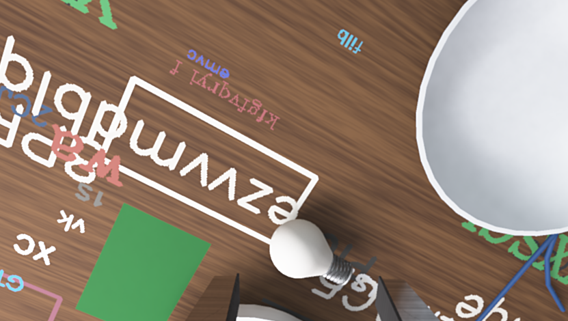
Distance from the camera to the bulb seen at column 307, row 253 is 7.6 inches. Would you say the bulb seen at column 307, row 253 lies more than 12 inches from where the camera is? No.
